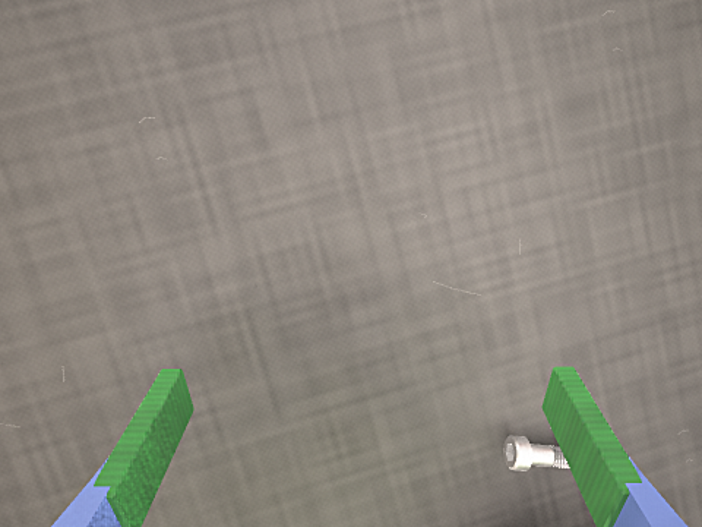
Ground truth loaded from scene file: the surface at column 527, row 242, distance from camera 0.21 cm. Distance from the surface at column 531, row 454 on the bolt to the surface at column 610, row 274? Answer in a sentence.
I get 7.6 cm.

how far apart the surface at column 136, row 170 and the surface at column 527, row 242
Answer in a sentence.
It comes to 14.3 cm.

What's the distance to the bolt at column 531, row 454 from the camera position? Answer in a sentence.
It's roughly 15.4 cm from the lens.

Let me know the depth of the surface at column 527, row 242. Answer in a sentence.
0.21 cm can't be right. It looks like about 15.8 cm.

